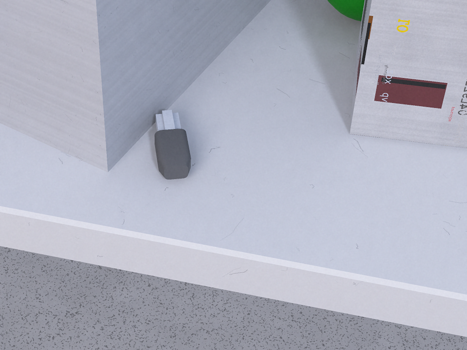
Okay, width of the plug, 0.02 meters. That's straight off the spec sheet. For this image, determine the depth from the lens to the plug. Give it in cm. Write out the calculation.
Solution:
Actual span ≈ 2.0 cm (from the question)
Edge pixels: (155, 147), (187, 142)
Apparent span = sqrt((187 - 155)^2 + (147 - 142)^2) = 32 px
Focal length ≈ 1030 px
Distance from the camera = focal length * actual span / apparent span = 1030 * 2.0 / 32 = 64.4 cm
